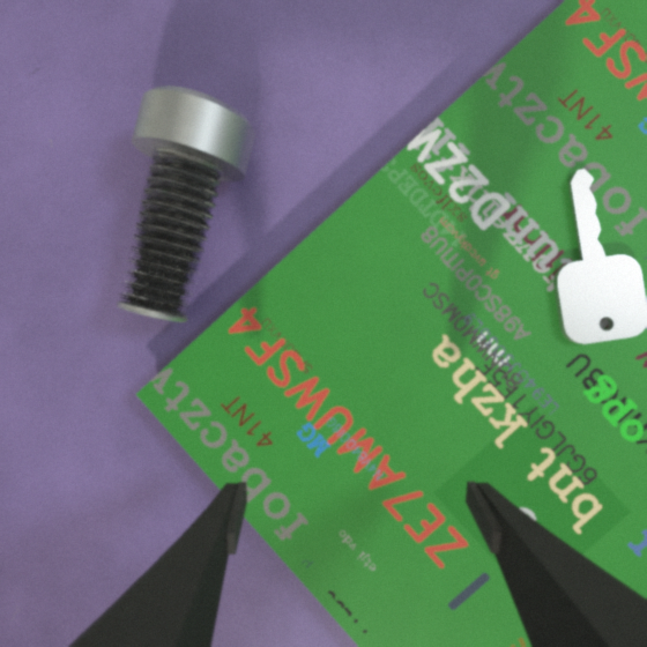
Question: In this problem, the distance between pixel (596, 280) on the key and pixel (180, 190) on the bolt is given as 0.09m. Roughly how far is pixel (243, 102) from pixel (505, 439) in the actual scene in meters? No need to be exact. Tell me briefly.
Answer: Straight line: 0.1m.

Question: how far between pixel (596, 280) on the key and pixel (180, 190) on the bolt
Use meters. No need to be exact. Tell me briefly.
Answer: According to the information above, 0.09m.

